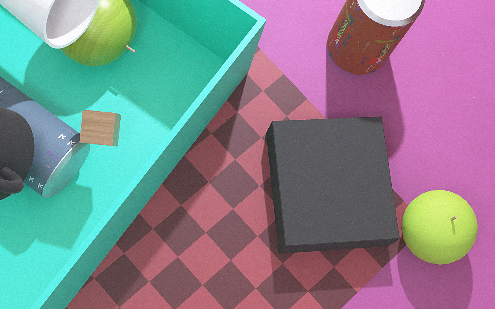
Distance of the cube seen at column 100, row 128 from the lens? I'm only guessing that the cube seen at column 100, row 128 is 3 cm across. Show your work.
Physical span ~ 3.3 cm
Edges: (81, 126), (119, 129)
Span in pixels = sqrt((119 - 81)**2 + (129 - 126)**2) = 38 px
Focal length ~ 840 px
Distance from the camera = focal length * physical span / span in pixels = 840 * 3.3 / 38 = 72.9 cm
